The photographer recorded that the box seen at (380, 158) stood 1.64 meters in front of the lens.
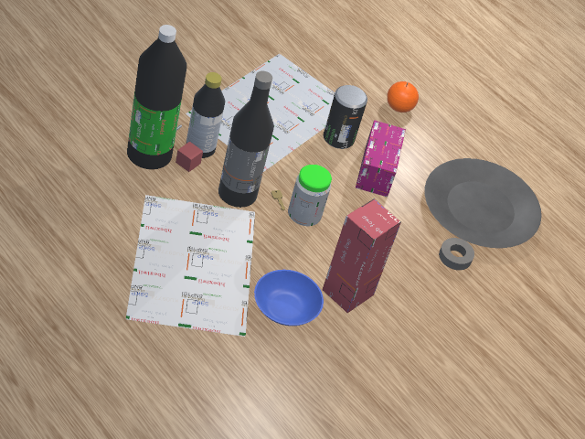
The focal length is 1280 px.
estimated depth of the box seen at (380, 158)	1.64 meters
